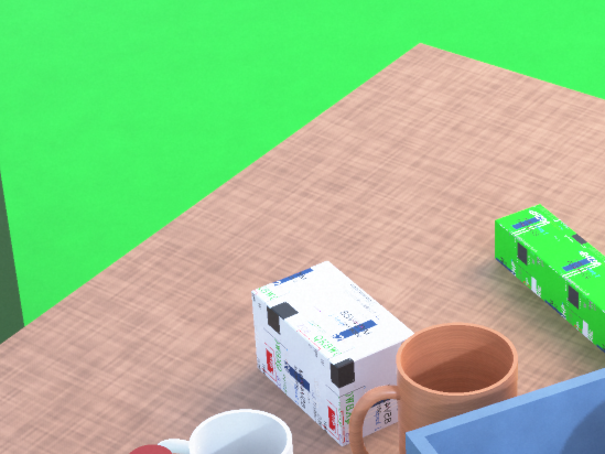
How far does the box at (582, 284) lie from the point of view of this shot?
1.68 m.
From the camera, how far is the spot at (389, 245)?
1.81 m.
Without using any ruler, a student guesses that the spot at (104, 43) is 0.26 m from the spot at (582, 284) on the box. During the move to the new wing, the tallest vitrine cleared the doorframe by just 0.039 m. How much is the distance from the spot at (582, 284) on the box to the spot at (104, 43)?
2.27 m.
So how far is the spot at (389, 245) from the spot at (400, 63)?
0.32 m.
